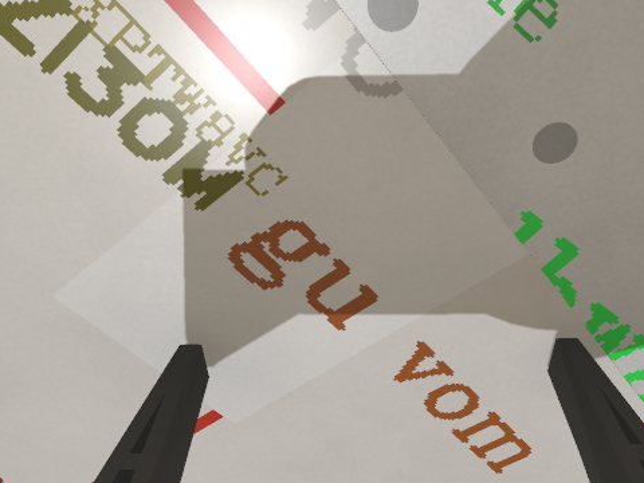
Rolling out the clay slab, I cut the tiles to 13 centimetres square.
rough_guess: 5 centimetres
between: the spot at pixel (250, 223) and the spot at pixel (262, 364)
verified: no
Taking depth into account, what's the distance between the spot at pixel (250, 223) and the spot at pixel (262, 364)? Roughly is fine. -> 3 centimetres
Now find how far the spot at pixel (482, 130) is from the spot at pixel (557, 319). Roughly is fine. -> 4 centimetres
